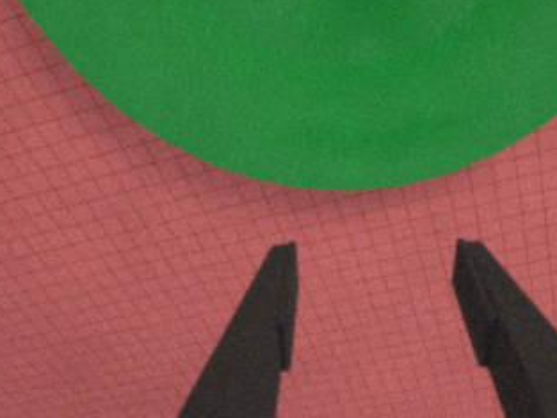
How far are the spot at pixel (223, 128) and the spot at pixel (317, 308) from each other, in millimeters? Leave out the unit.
127
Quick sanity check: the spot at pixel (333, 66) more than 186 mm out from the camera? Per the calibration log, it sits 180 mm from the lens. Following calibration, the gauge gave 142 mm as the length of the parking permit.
no
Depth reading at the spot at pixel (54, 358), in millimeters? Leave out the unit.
314
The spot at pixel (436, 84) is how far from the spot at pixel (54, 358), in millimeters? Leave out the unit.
276
